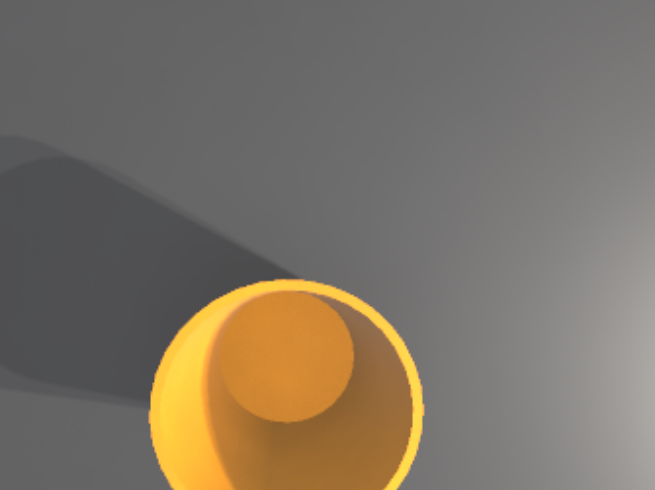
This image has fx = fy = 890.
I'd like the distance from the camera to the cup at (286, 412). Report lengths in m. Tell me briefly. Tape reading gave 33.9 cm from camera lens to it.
According to the information above, 0.339 meters.

